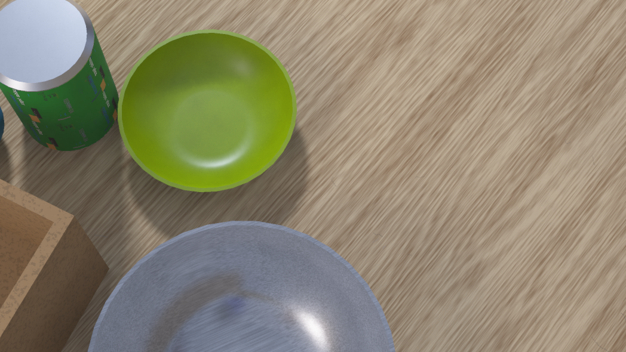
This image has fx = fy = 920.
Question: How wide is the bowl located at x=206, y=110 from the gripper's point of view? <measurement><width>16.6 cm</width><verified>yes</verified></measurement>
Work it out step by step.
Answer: Actual span ≈ 16.6 cm, as given
So the width is 16.6 cm.
